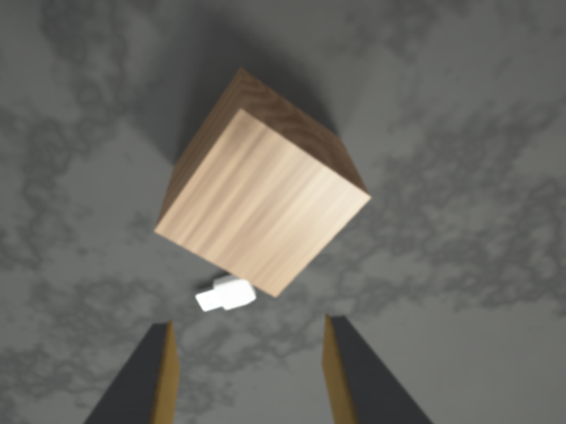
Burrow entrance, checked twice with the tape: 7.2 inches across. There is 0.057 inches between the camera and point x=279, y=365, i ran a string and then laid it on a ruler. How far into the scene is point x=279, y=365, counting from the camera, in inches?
0.057 inches can't be right. It looks like about 11.4 inches.
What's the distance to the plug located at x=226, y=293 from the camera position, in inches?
9.7 inches or so.
